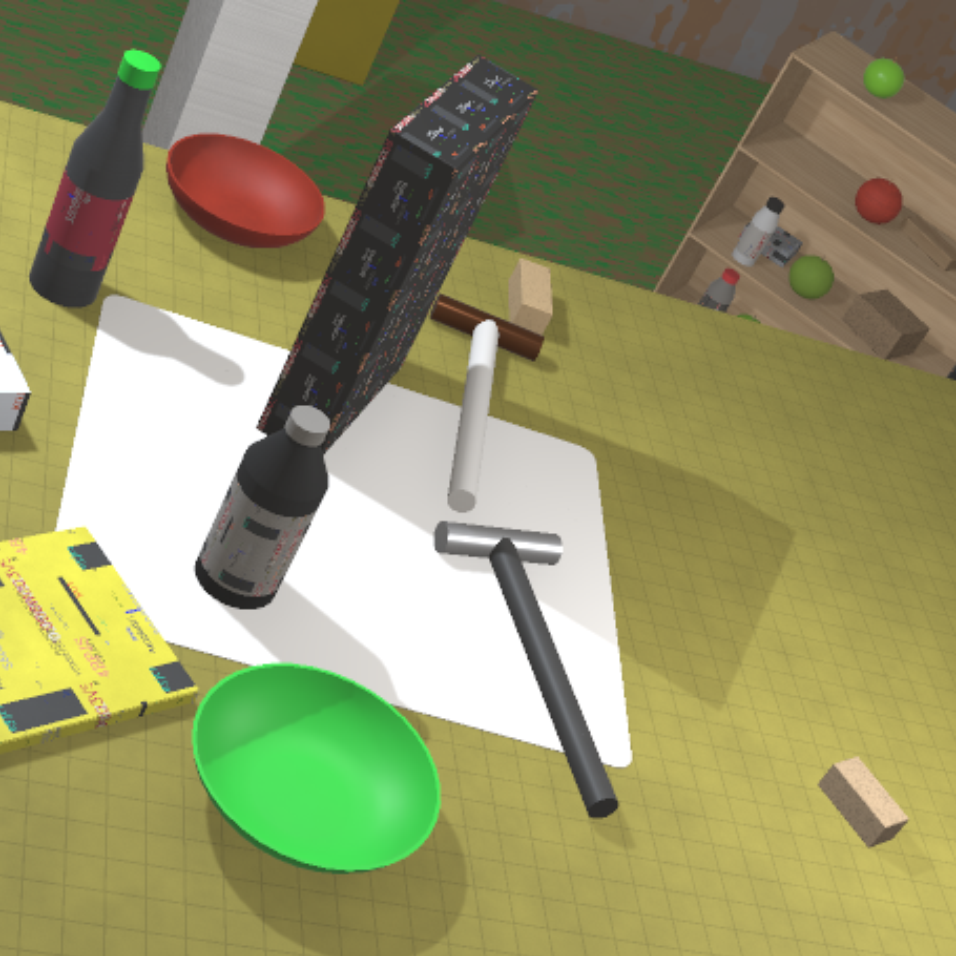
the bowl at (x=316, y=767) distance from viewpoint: 1.4 metres.
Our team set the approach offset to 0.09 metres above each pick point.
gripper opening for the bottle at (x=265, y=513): 0.06 metres.
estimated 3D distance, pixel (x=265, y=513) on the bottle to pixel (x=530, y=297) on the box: 0.59 metres.
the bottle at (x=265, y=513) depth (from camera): 1.43 metres.
